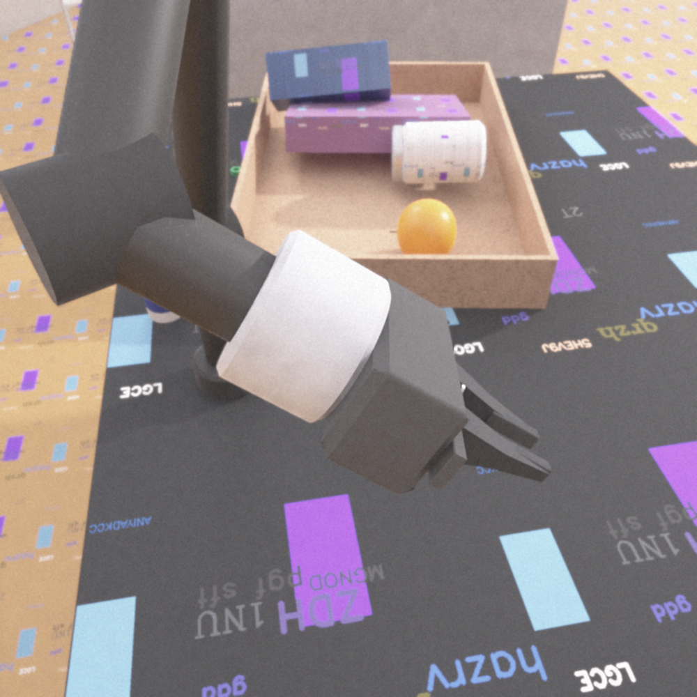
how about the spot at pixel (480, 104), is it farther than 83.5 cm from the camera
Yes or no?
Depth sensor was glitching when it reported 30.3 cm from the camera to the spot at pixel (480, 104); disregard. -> Yes
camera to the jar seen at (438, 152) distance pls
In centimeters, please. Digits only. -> 92.5
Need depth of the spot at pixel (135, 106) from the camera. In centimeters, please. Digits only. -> 25.7
